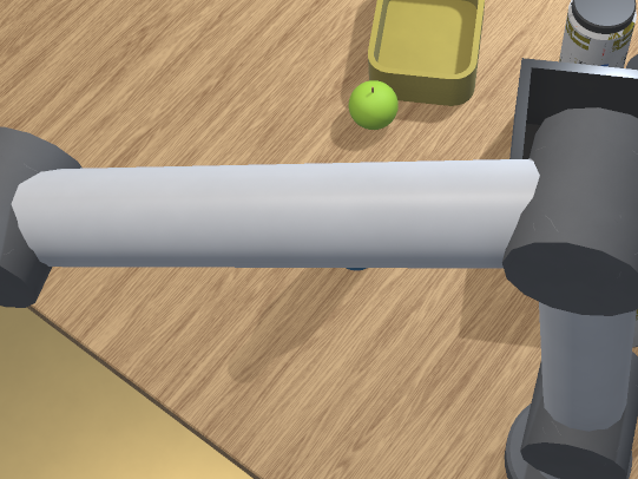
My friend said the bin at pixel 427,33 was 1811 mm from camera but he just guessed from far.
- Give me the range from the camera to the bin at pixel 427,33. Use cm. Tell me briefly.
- Seen from the camera, the bin at pixel 427,33 lies at a depth of 155 centimetres.
